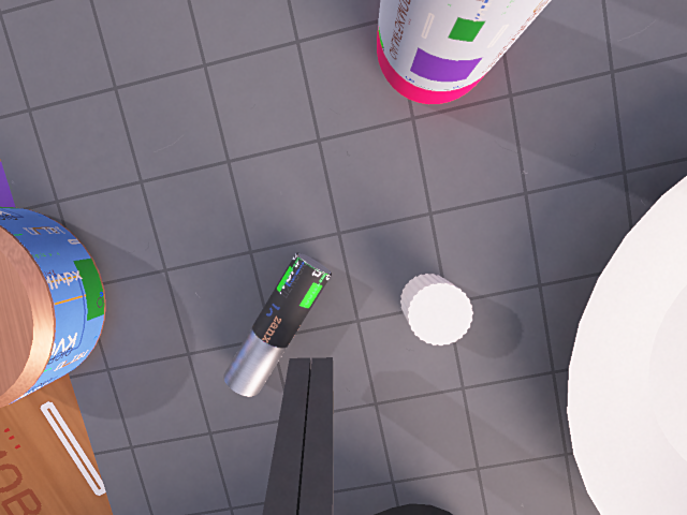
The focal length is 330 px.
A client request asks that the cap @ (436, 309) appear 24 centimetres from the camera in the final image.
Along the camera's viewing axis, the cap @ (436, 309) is 13 centimetres out.
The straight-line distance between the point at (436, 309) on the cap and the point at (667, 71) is 13.9 centimetres.
